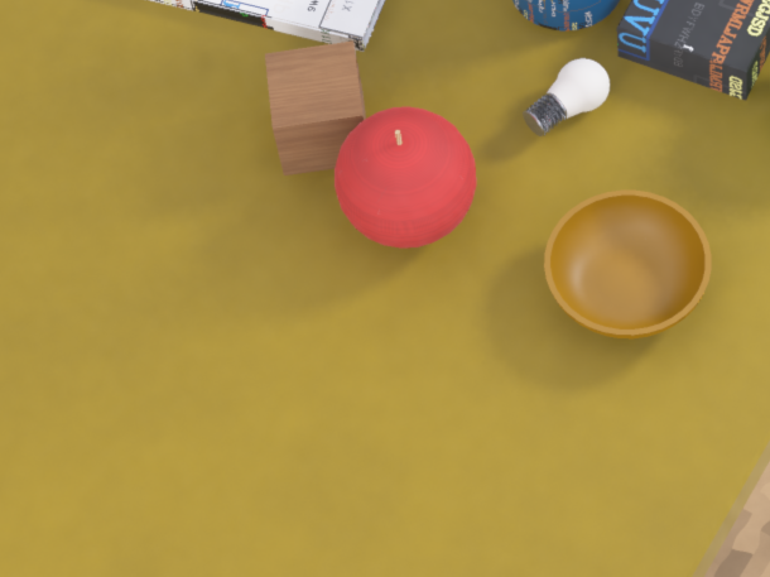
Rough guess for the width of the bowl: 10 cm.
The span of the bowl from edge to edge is 8 cm.
